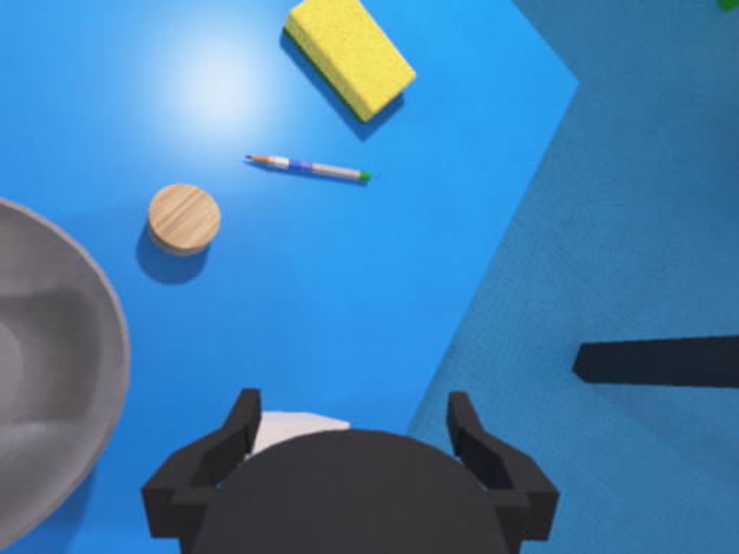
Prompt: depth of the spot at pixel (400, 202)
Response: 40.9 cm

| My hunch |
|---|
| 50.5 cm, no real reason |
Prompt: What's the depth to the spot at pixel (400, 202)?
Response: 40.9 cm

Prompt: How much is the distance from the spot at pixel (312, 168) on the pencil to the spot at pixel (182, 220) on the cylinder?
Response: 11.4 cm

